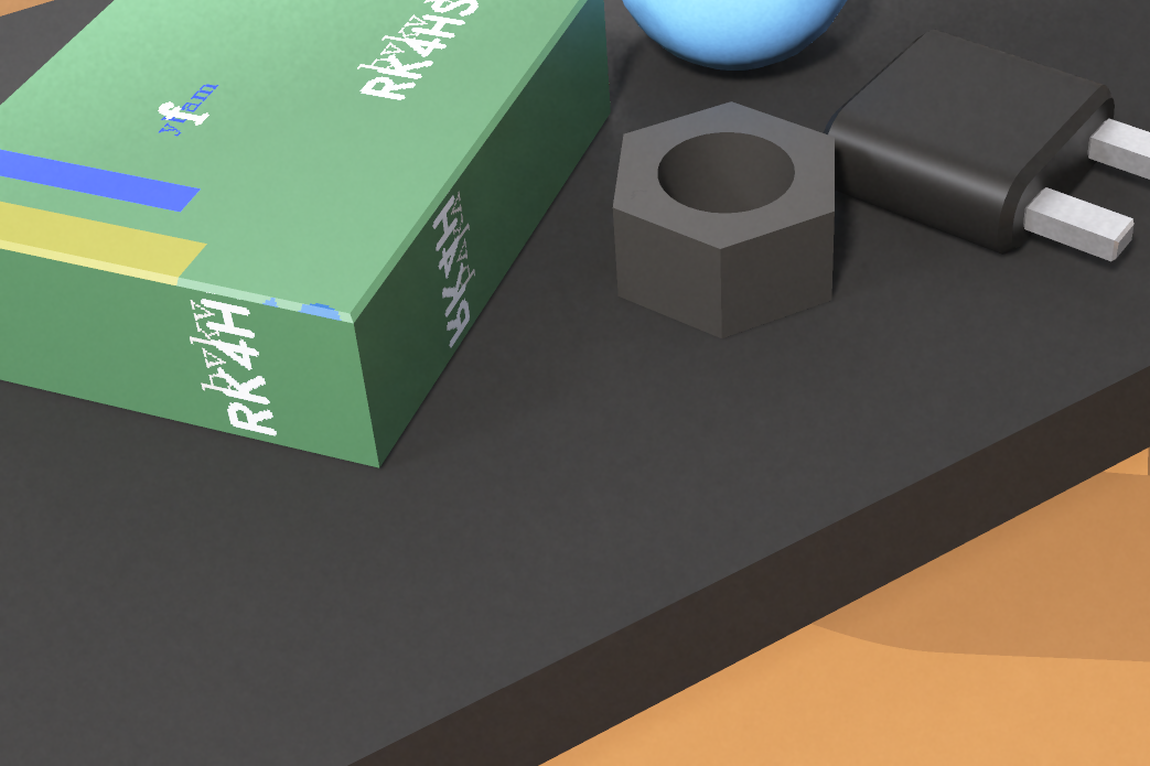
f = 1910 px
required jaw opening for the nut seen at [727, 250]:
3.2 cm
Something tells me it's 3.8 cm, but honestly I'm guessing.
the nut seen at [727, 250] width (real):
3.2 cm
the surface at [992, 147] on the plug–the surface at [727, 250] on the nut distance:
4.8 cm
